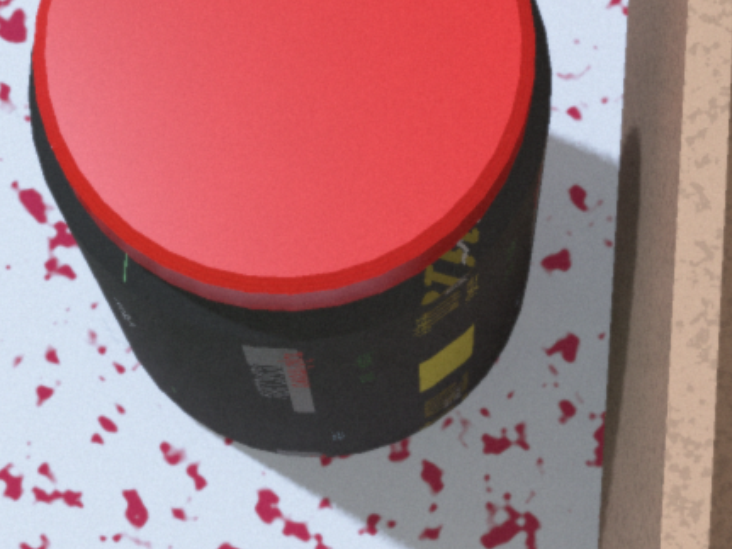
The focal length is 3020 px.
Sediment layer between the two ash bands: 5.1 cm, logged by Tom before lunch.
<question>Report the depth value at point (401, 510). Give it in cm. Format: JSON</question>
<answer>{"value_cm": 53.9}</answer>
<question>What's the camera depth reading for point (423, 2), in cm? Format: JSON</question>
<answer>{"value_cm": 42}</answer>
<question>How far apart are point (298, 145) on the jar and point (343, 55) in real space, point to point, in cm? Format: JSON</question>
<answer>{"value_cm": 1.4}</answer>
